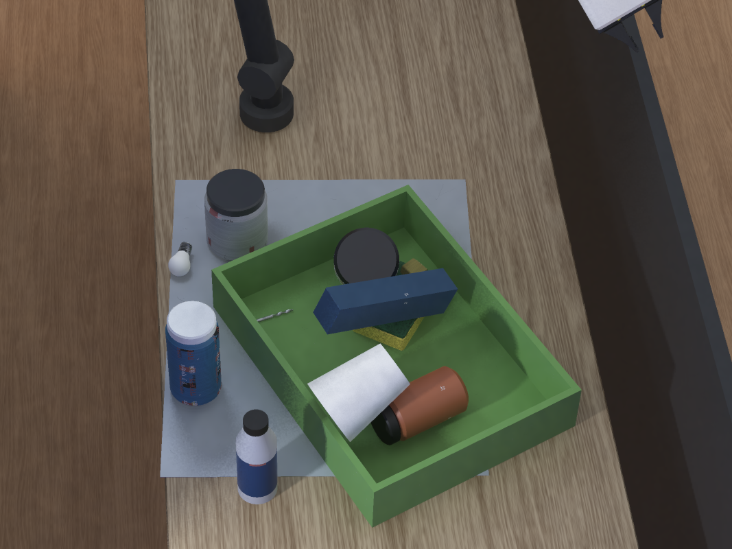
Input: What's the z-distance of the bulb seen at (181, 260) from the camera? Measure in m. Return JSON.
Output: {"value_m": 2.61}
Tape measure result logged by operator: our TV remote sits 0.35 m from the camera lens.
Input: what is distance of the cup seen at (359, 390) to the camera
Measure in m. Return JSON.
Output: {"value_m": 2.36}
